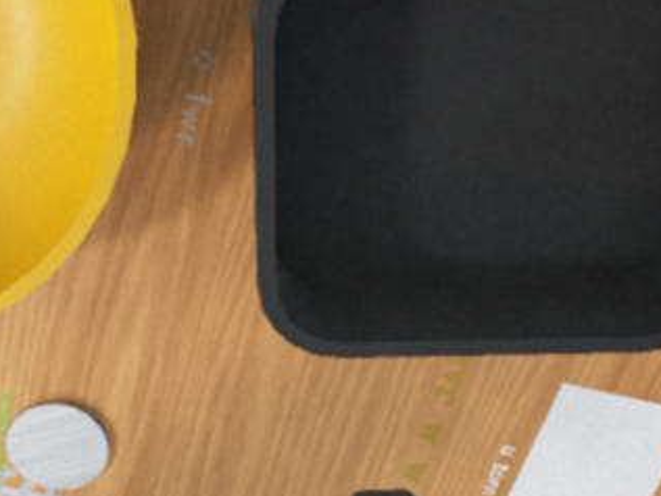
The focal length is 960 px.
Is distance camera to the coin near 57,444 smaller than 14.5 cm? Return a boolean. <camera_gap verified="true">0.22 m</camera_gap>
false
